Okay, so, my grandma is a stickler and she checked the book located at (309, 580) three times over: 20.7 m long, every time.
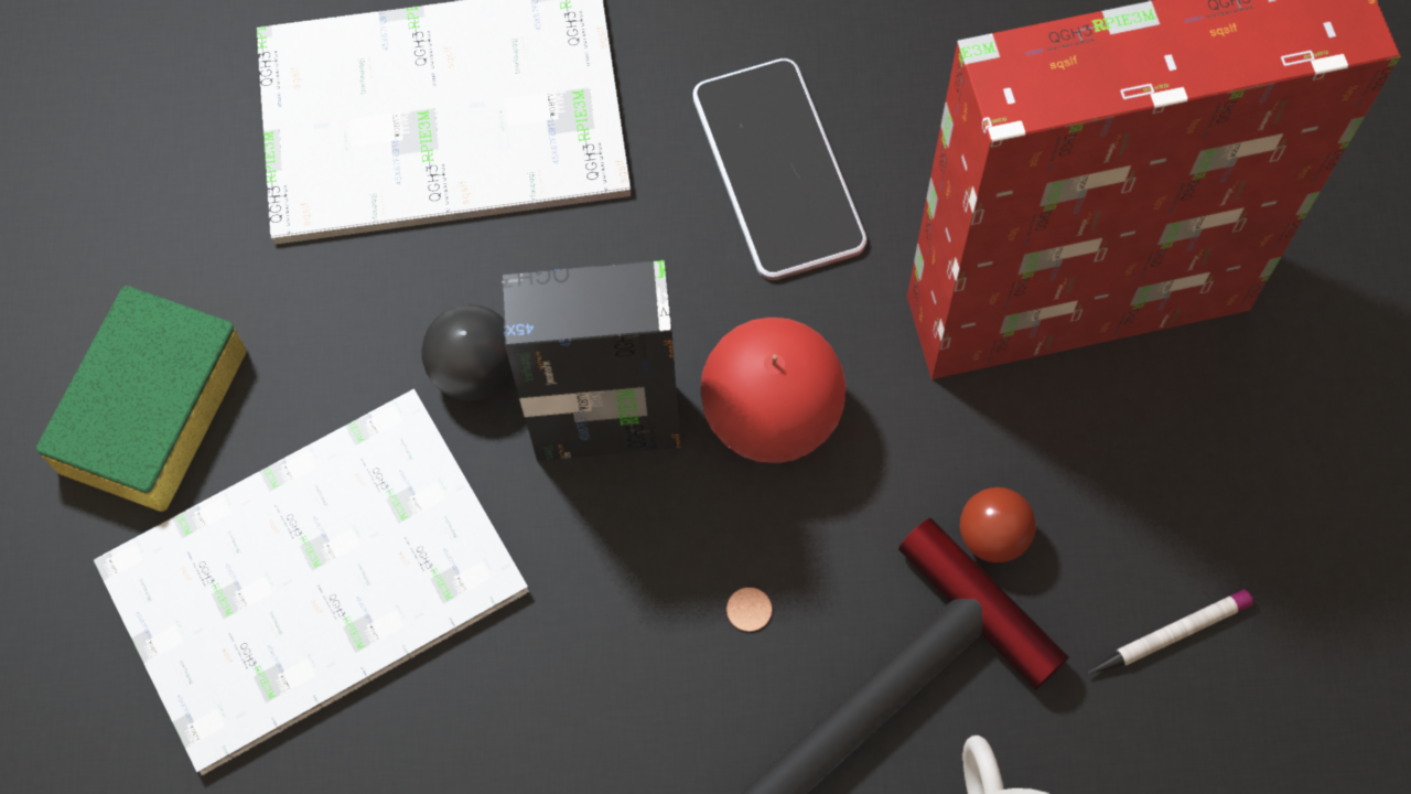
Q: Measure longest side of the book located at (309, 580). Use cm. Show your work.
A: 20.7 m can't be right, so I'll go by the picture.
Depth: about 110.2 cm
Edges: (147, 668), (469, 487)
Size in the image = sqrt((469 - 147)^2 + (668 - 487)^2) = 369 px
Focal length: about 1920 px
Actual size = depth * size in the image / focal length = 110.2 * 369 / 1920 = 21.2 cm
